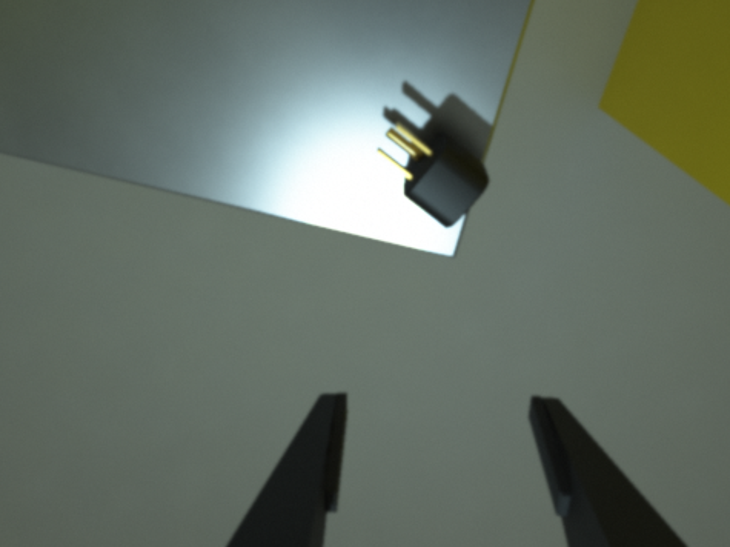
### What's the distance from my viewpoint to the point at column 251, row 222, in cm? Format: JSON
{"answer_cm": 114.6}

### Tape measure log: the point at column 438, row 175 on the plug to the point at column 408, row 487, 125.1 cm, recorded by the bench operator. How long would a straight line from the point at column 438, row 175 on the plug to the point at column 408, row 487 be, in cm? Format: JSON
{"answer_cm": 125.1}

